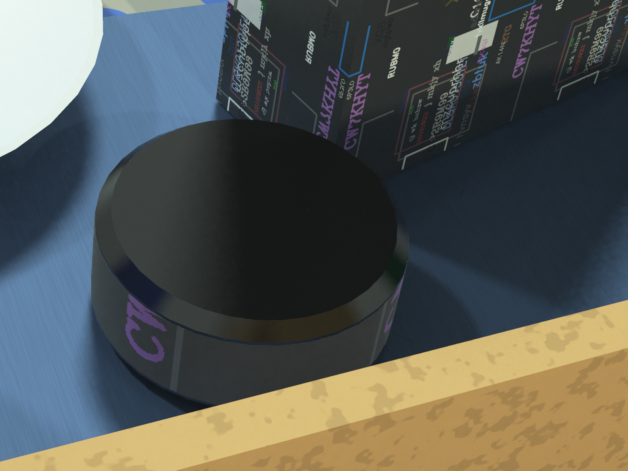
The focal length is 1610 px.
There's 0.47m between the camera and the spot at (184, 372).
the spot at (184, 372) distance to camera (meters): 0.47
